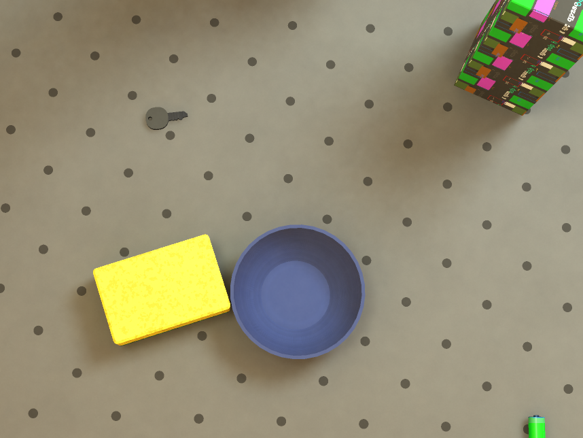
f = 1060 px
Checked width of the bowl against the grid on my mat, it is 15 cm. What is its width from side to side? 15 cm
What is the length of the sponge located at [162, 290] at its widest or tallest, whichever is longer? It's 13 cm long.
